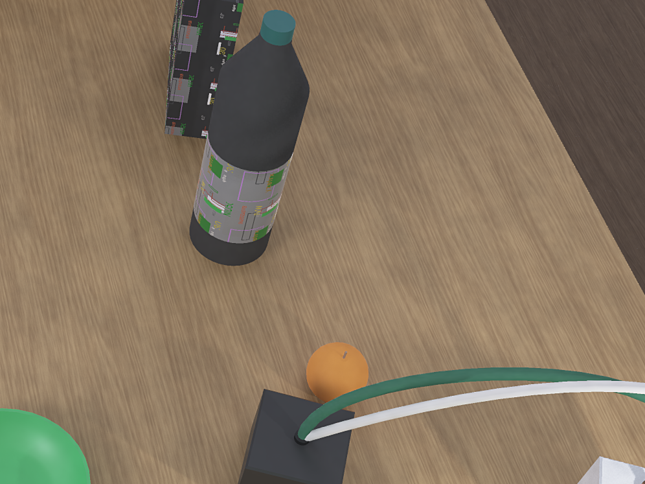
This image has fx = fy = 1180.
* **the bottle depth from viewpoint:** 1141mm
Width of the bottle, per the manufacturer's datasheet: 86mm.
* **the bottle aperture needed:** 86mm
